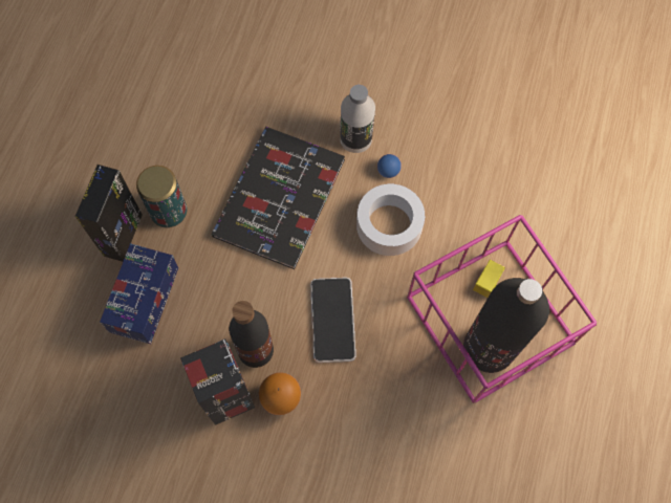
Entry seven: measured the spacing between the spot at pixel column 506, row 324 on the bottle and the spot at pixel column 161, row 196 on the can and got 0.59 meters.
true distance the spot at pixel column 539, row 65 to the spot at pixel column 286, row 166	0.525 meters
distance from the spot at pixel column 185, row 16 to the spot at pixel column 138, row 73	0.152 meters
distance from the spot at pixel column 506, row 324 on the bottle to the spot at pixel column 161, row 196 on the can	0.59 meters
